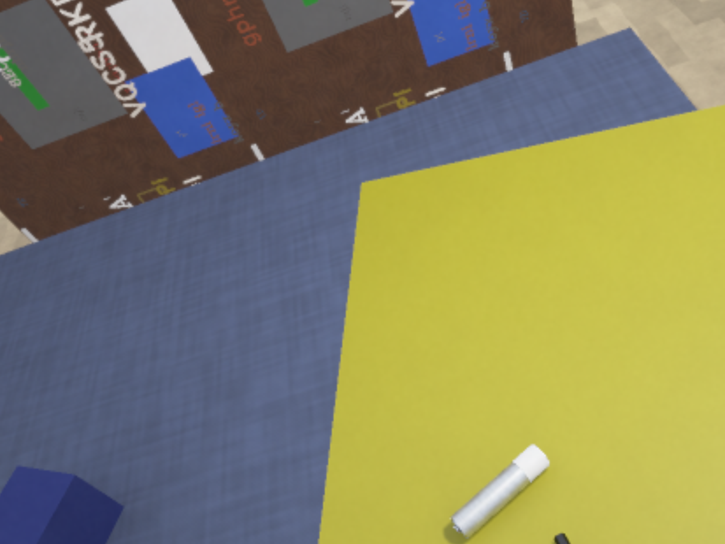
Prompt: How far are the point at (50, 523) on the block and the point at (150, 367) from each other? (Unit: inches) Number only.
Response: 4.3

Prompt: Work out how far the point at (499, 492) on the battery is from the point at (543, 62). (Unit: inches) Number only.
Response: 11.9

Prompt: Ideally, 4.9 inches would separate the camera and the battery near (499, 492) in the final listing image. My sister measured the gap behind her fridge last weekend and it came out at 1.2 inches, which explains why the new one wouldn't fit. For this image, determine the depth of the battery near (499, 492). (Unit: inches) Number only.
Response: 10.1

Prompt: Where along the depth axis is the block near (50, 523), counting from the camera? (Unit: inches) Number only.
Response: 11.5

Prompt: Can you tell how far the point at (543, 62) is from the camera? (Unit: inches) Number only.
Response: 17.6

